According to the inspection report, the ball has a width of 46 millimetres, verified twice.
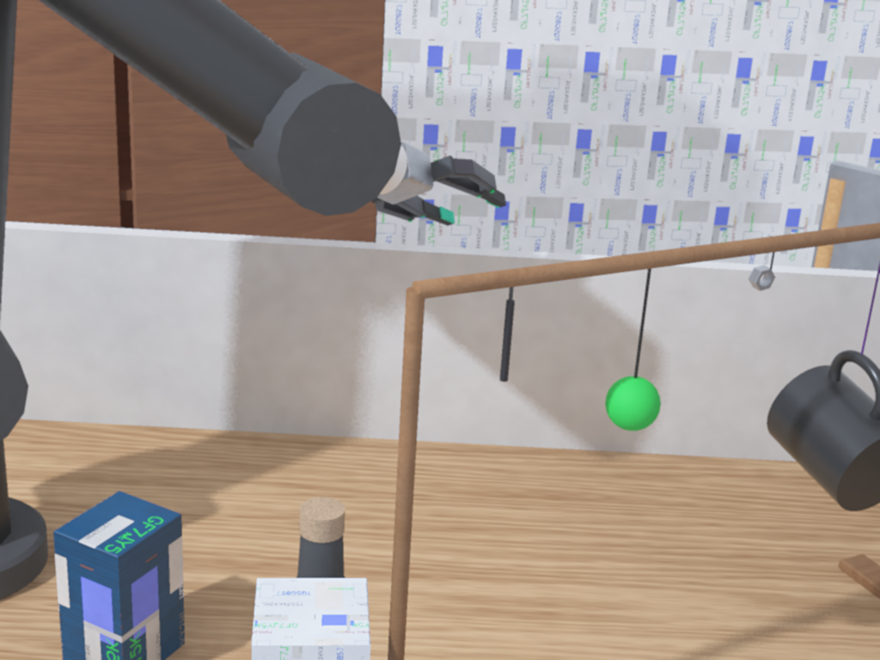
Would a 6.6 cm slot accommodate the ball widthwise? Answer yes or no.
Yes.
